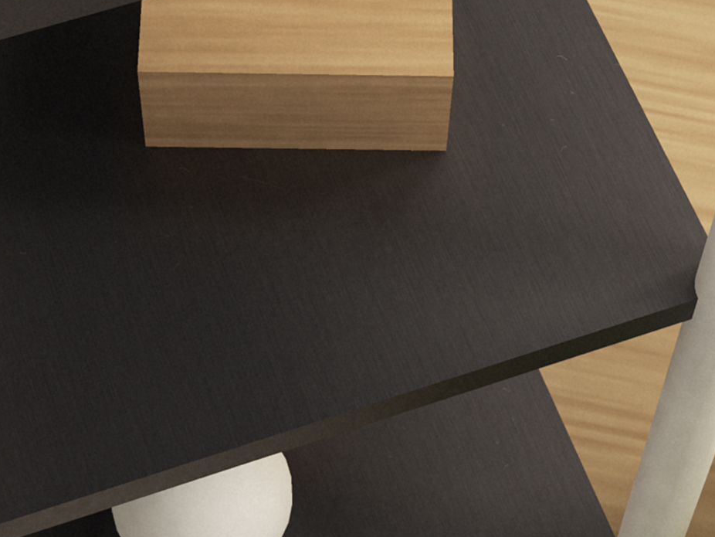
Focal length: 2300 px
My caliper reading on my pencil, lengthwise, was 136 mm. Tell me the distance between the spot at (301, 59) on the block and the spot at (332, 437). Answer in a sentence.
The 3D distance between the spot at (301, 59) on the block and the spot at (332, 437) comes to 231 mm.

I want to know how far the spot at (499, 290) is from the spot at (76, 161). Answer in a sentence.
The straight-line distance between the spot at (499, 290) and the spot at (76, 161) is 114 mm.

